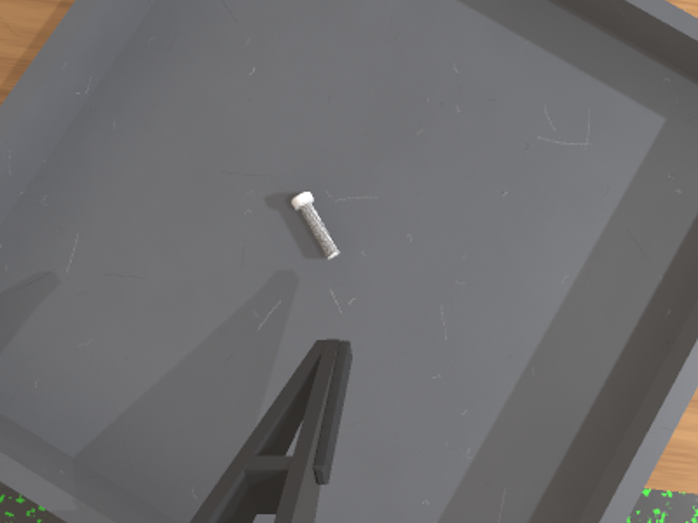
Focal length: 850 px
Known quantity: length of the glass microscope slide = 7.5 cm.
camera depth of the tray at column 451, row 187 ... 32.1 cm
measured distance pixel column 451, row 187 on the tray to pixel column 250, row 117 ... 8.1 cm
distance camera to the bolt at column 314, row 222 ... 32.1 cm
